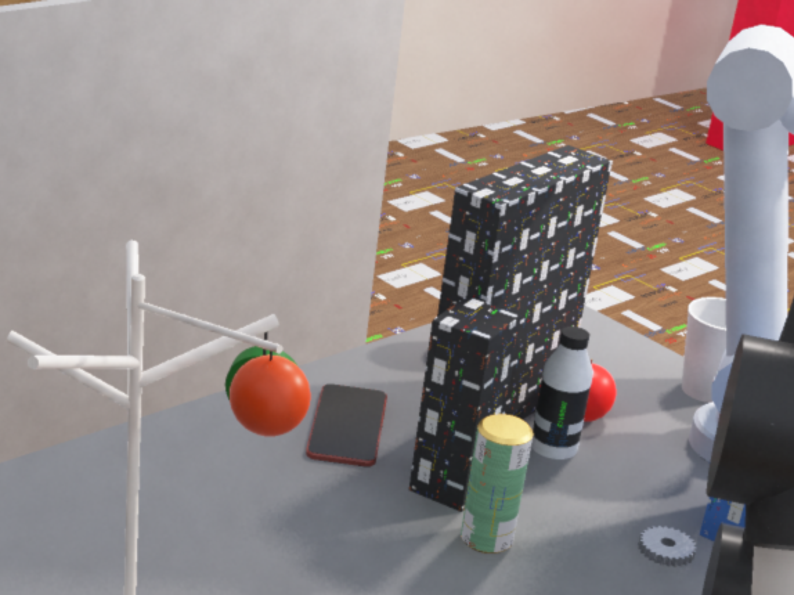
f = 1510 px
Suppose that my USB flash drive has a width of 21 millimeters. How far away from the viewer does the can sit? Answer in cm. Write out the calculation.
Actual size ~ 5.2 cm
Edges: (469, 479), (522, 488)
Size in pixels = sqrt((522 - 469)**2 + (488 - 479)**2) = 54 px
Depth = focal length * actual size / size in pixels = 1510 * 5.2 / 54 = 145.4 cm
